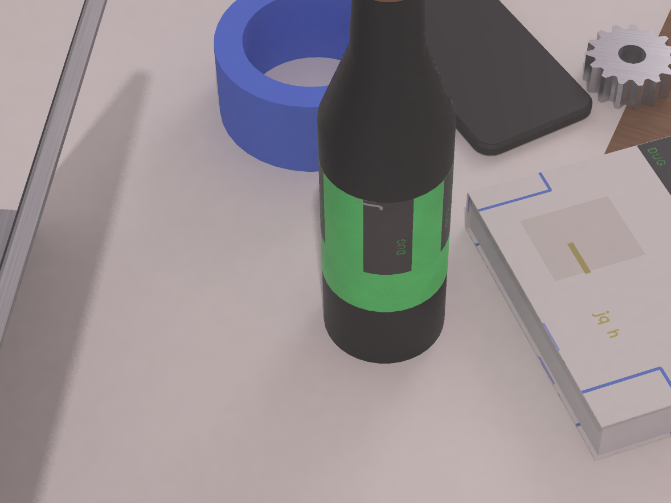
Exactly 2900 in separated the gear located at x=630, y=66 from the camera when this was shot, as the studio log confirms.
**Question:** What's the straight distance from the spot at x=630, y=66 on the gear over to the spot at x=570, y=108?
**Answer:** about 1.6 in

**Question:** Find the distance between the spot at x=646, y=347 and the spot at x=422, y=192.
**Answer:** about 5.5 in

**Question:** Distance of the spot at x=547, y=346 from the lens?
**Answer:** about 30.1 in

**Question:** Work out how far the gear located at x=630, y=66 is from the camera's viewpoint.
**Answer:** Roughly 34.8 in. The 2900 in figure must have the wrong number or unit.

